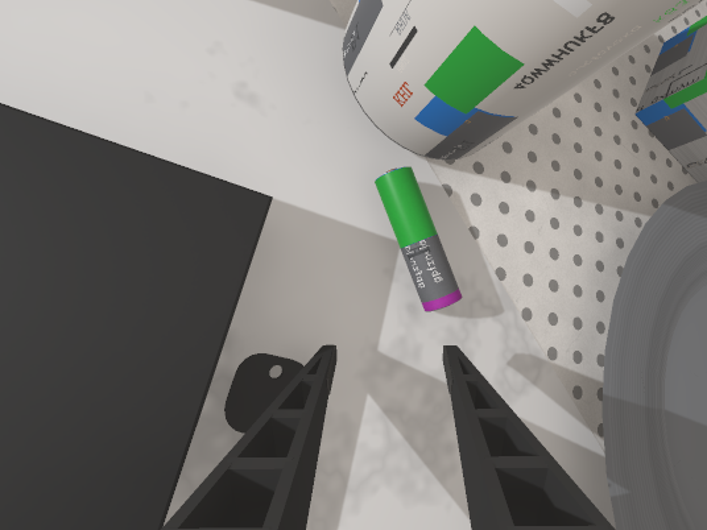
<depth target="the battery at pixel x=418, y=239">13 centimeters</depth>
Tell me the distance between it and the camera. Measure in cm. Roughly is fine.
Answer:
13 centimeters, as you mentioned.
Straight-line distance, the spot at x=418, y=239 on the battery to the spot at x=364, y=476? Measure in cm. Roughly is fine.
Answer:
Straight line: 8 centimeters.
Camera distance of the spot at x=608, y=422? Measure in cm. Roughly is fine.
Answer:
14 centimeters.
